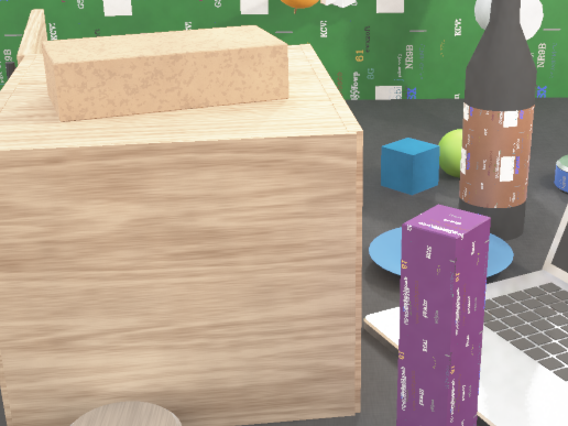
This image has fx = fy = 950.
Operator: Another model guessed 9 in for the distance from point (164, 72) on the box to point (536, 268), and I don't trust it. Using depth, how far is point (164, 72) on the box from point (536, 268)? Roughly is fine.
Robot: 19 in.
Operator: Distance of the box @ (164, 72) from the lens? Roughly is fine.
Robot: 28 in.
